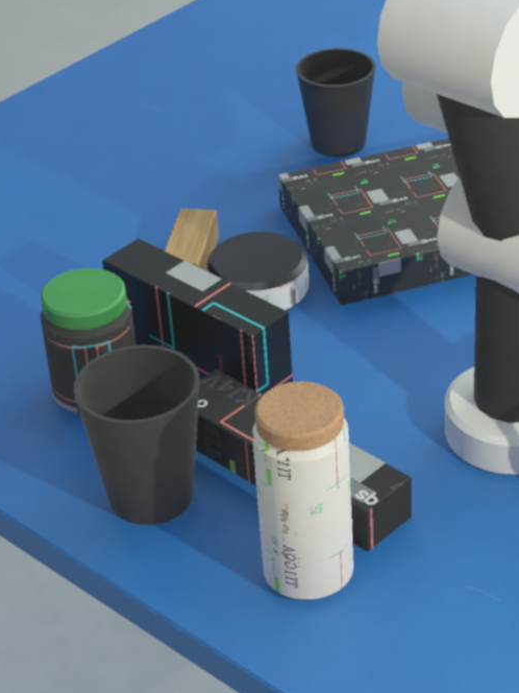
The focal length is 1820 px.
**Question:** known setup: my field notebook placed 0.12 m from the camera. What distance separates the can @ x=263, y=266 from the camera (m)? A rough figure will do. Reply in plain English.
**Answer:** The can @ x=263, y=266 sits about 1.5 m away.

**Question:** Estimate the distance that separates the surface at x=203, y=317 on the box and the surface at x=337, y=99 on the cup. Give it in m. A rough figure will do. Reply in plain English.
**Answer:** Around 0.4 m, point to point.

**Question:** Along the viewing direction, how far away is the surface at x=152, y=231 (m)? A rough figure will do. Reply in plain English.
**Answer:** Estimated at 1.6 m.

